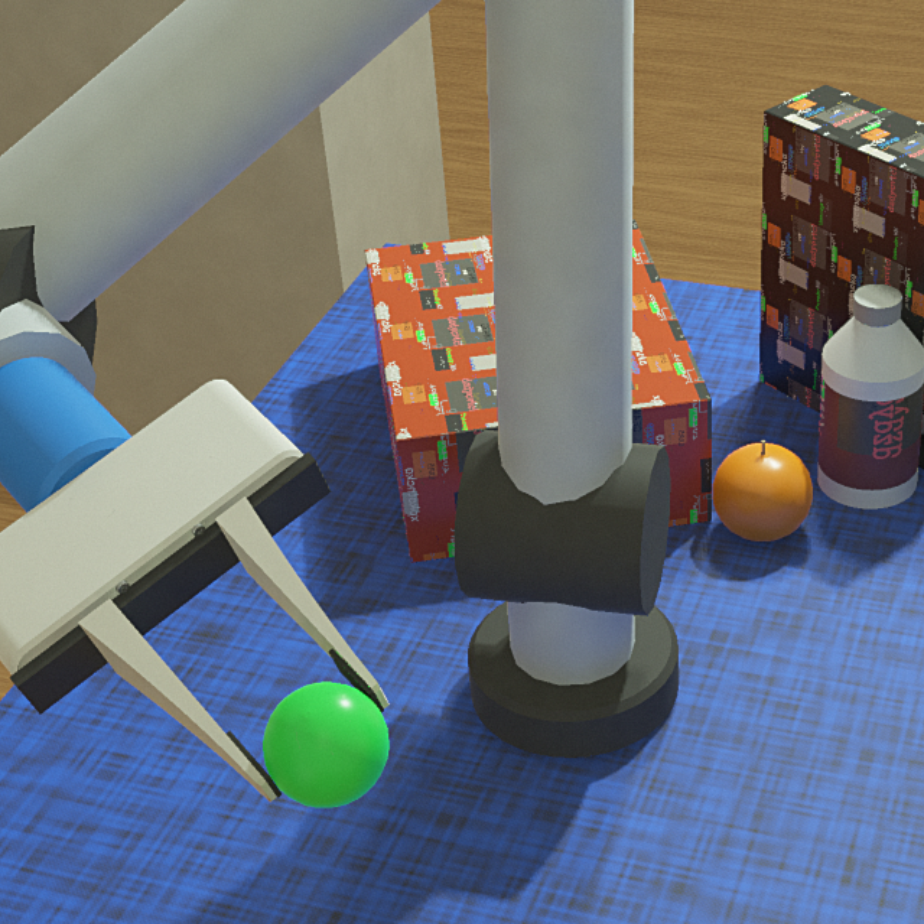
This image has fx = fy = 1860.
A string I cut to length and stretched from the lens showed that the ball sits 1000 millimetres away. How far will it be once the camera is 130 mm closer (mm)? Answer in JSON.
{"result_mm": 870}
